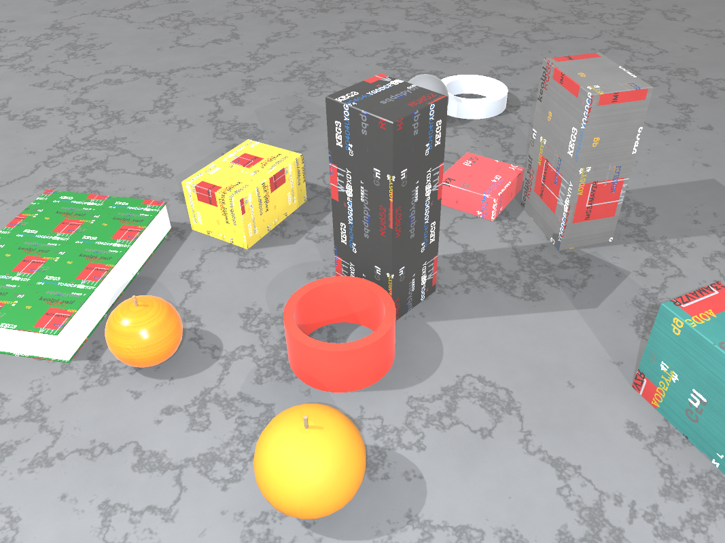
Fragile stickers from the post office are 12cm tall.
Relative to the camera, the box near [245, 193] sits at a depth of 66.1cm.
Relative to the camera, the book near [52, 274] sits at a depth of 60.7cm.
